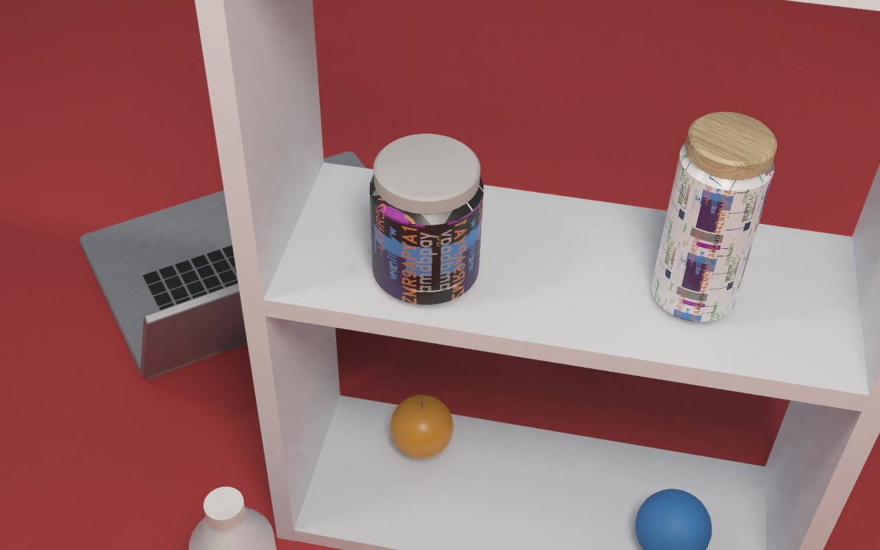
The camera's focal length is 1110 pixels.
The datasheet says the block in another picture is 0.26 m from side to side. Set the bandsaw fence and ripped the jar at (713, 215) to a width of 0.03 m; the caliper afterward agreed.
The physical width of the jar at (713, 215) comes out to 0.03 m.
